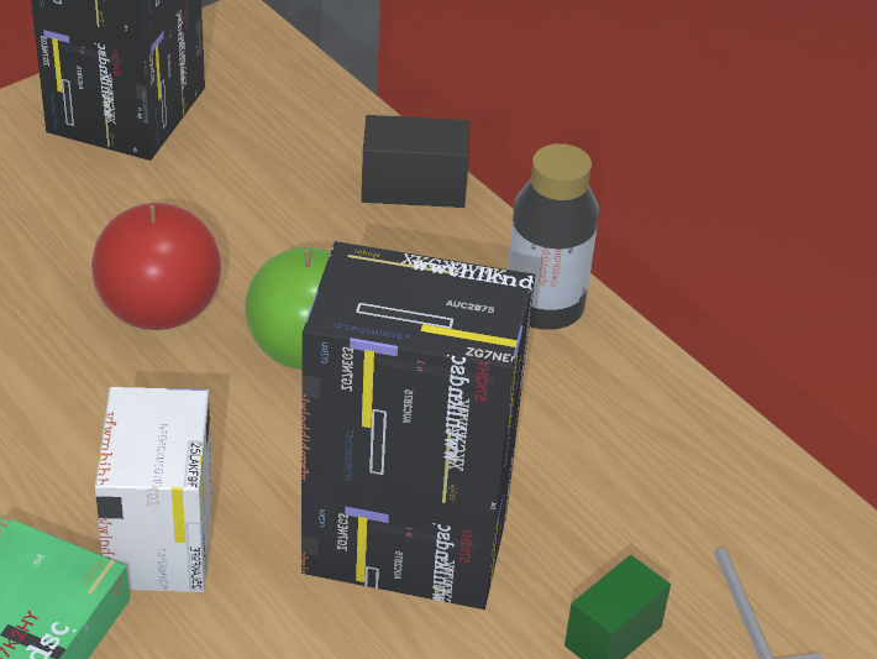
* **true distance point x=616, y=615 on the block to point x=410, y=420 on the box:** 5.3 in
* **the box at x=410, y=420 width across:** 3.8 in
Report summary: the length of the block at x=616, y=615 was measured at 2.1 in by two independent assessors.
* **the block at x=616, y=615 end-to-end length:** 2.1 in
